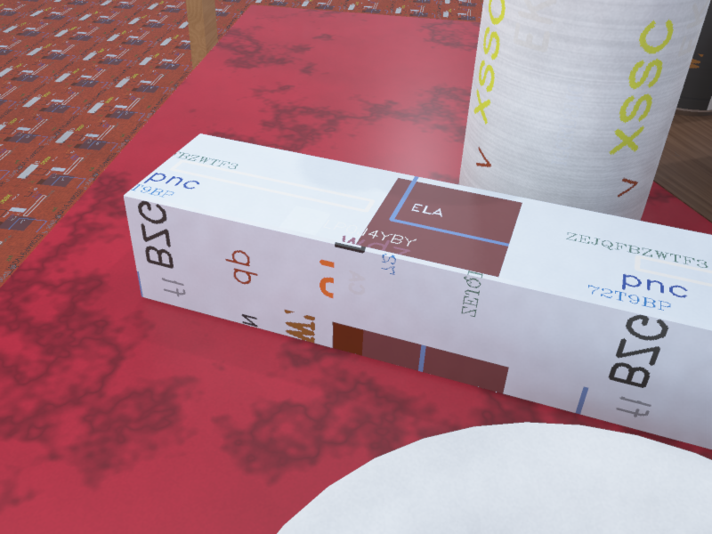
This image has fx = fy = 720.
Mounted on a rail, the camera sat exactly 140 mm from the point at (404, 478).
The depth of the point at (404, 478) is 140 mm.
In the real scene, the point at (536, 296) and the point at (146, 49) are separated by 2534 mm, point to point.
